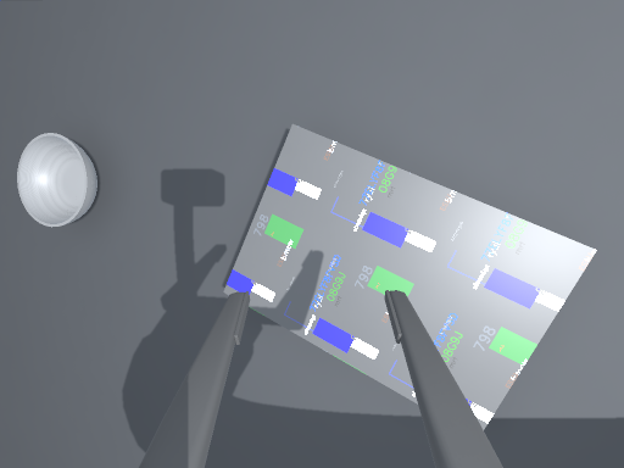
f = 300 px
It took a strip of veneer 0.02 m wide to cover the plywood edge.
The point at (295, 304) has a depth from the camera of 0.269 m.
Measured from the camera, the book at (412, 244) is 0.241 m away.
